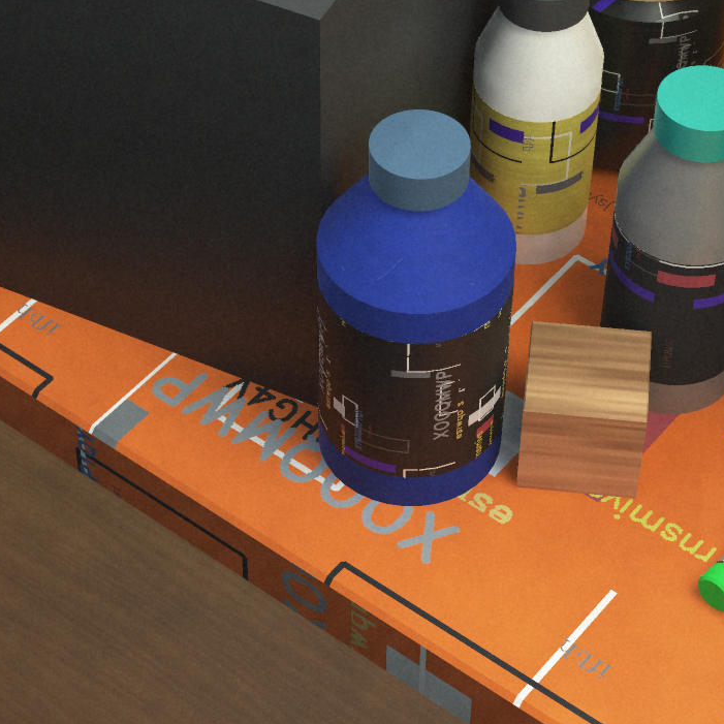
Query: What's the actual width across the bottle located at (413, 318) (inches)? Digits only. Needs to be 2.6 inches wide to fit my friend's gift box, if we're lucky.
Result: 2.3
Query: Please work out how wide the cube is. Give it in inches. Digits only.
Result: 1.5
